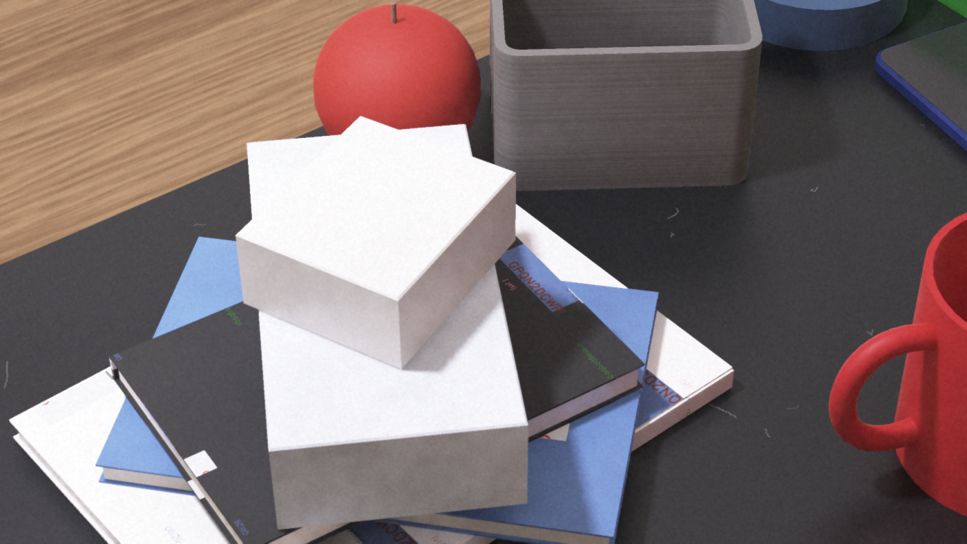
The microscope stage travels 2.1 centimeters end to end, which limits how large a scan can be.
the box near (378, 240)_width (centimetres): 7.9
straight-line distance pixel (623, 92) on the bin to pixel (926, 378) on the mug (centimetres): 20.2
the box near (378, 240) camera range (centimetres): 69.5
